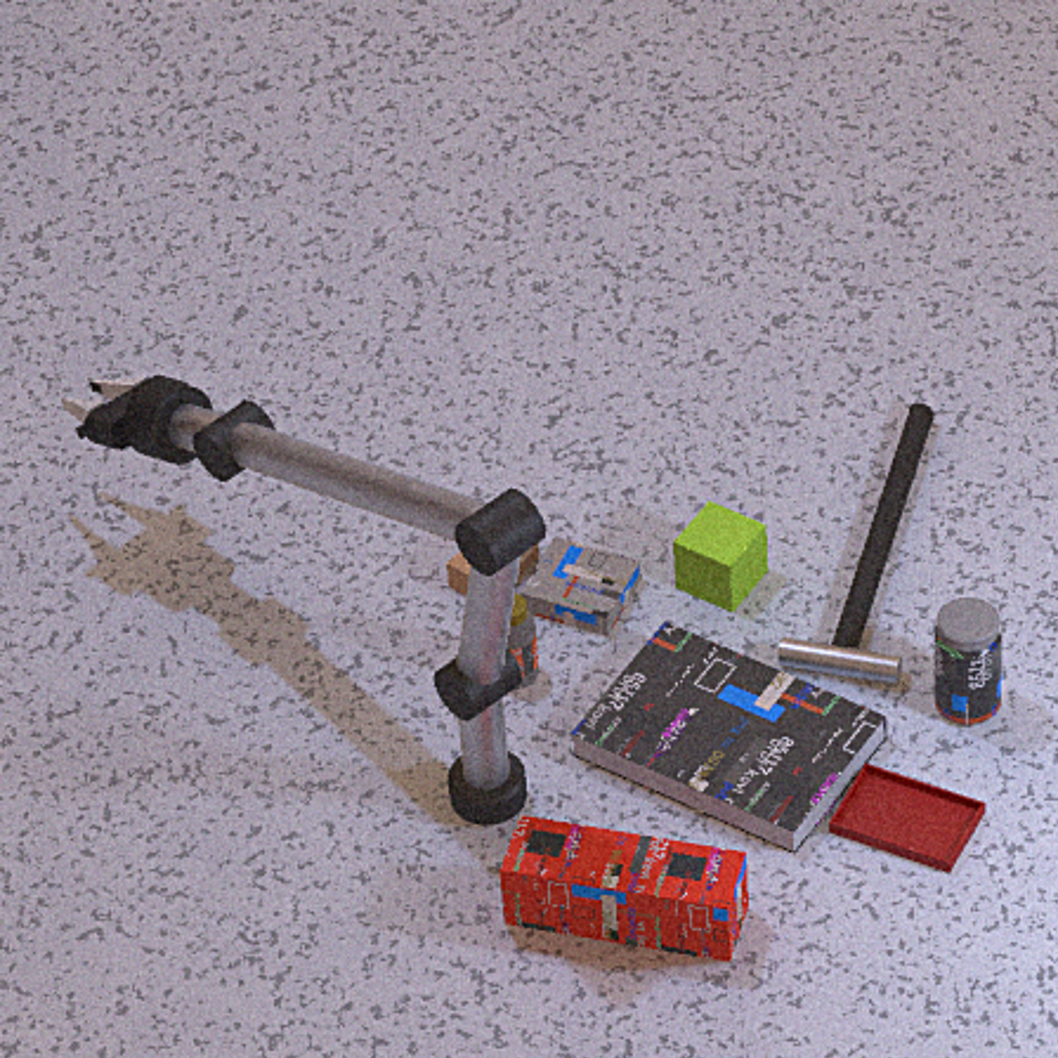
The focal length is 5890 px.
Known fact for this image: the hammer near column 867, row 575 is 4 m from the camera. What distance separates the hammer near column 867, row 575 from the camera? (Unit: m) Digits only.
4

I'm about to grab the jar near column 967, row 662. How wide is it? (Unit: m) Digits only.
0.04

